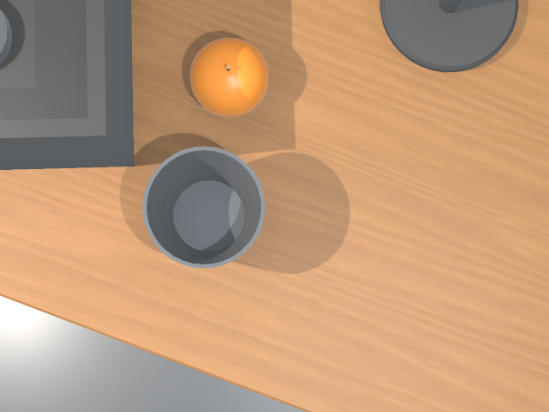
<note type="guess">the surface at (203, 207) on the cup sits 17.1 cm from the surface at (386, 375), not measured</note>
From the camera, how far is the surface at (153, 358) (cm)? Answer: Approximately 177.8 cm
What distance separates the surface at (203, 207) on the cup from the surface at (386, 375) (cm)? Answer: Approximately 20.1 cm
